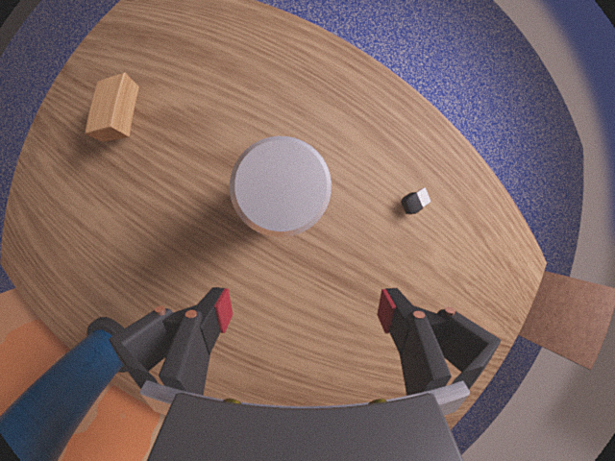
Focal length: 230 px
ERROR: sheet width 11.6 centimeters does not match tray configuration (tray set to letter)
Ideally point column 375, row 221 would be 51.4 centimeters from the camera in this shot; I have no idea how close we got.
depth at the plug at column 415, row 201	27.3 centimeters
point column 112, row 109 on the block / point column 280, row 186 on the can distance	24 centimeters
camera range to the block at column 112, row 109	17 centimeters
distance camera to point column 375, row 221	28.3 centimeters
